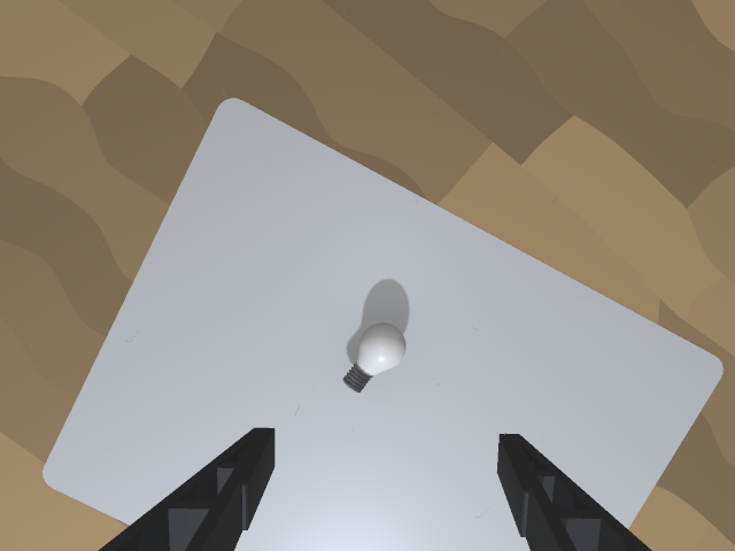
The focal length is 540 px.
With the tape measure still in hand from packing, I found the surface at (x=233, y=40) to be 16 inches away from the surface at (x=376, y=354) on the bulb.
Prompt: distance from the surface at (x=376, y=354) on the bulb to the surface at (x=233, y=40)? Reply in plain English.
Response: A straight line from the surface at (x=376, y=354) on the bulb to the surface at (x=233, y=40) would be 16 inches long.

